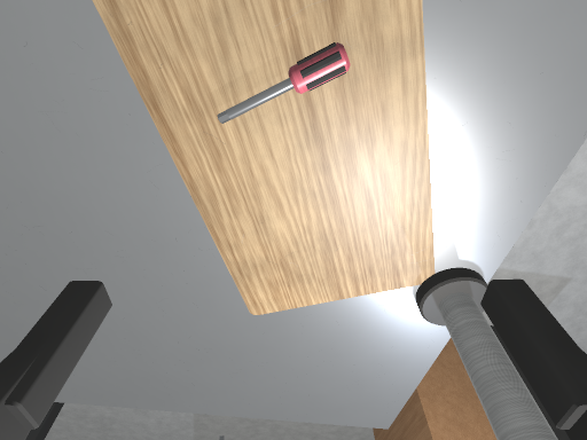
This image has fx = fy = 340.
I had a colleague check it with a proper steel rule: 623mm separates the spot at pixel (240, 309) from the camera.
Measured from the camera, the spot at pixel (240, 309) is 623mm away.
